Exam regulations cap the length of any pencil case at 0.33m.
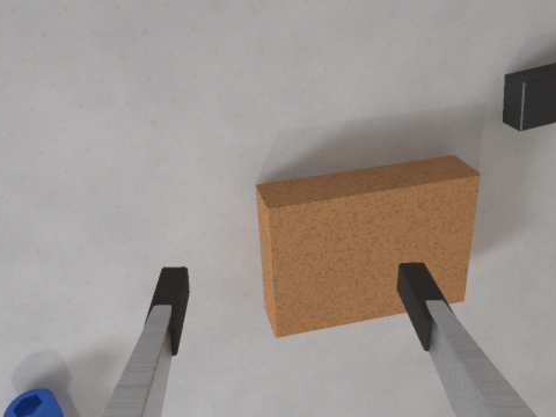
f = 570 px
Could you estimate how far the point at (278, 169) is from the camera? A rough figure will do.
0.32m
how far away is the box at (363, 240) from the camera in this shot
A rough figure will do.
0.32m
